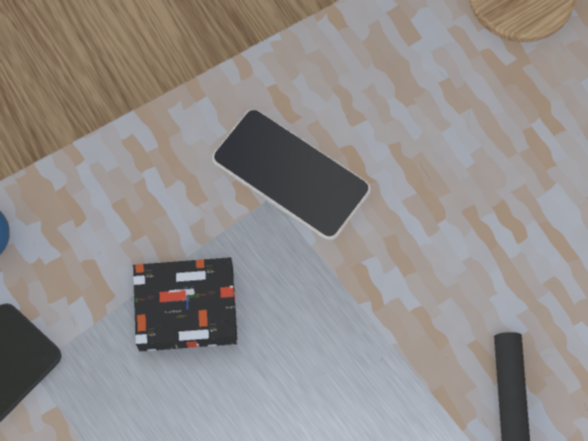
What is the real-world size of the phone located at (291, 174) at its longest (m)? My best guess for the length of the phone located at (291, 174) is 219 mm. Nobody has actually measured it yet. Around 0.145 m.
